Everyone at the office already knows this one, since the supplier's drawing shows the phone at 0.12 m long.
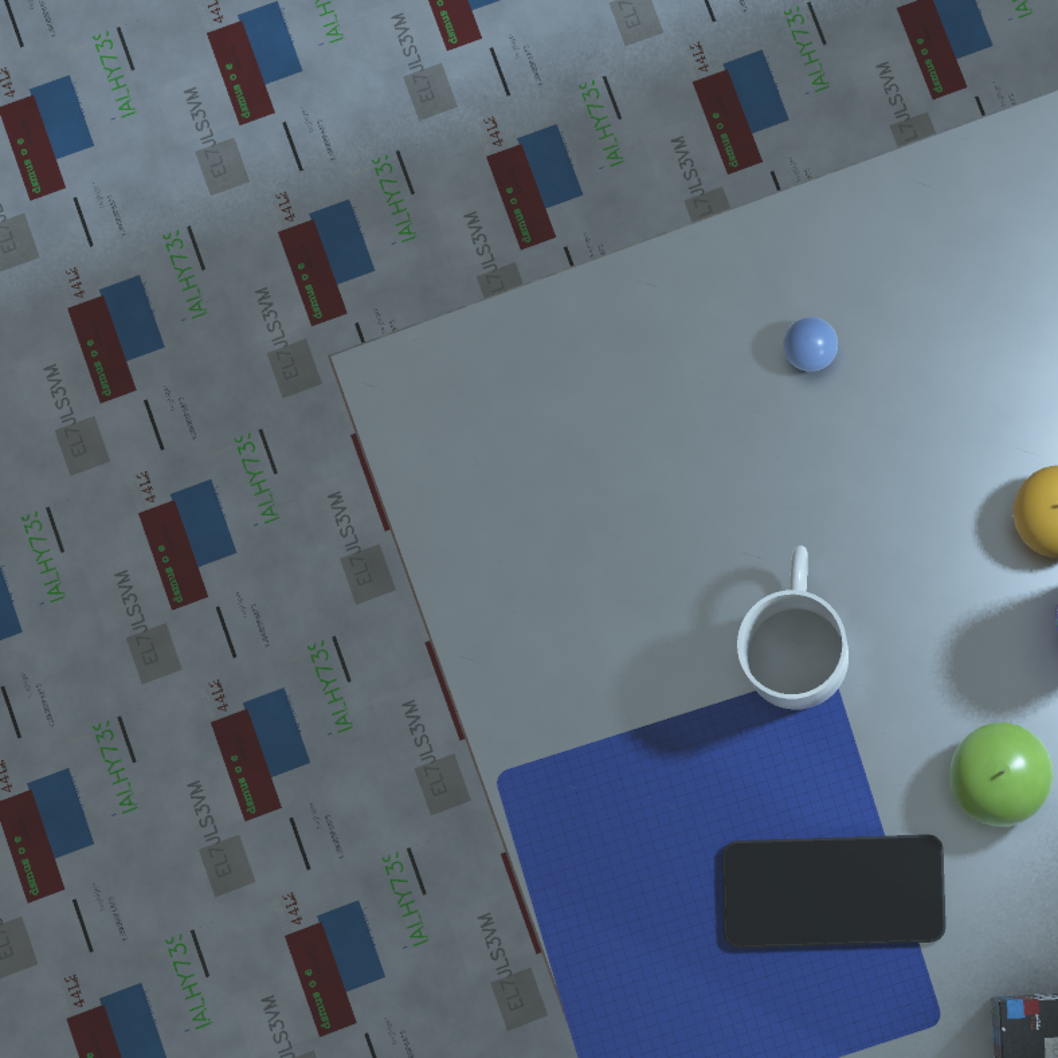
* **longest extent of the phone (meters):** 0.12
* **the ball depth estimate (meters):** 1.57
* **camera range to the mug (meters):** 1.58
